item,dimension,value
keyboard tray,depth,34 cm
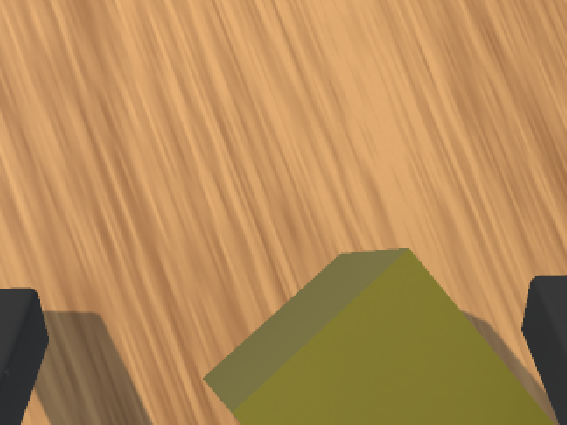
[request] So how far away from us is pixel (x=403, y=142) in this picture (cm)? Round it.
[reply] about 14 cm
